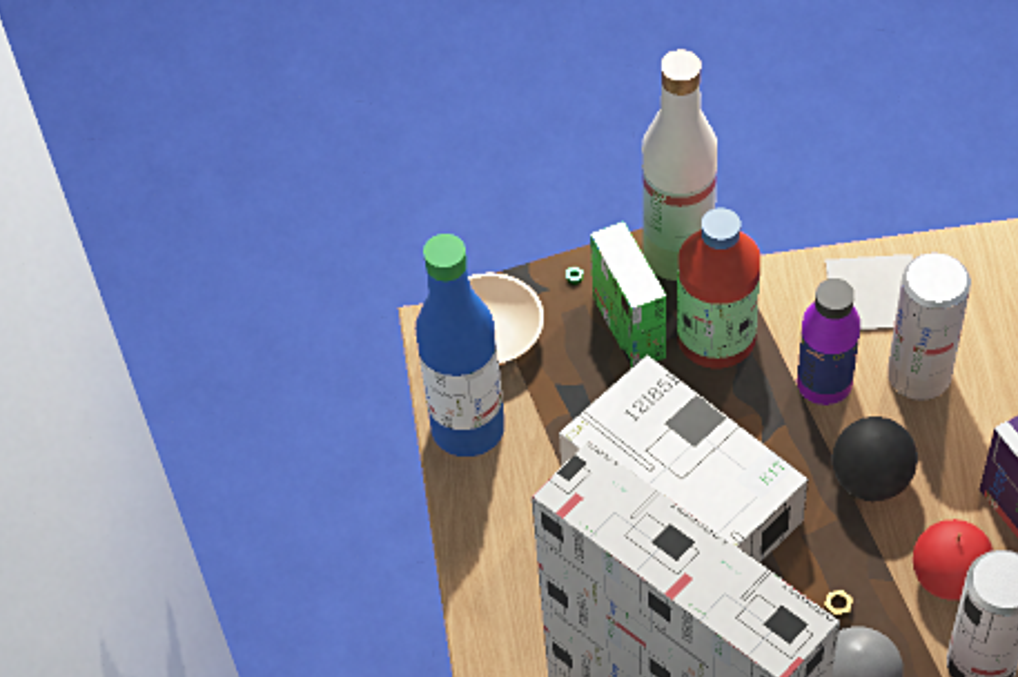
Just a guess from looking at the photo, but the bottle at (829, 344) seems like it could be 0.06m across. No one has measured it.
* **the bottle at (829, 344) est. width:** 0.04m
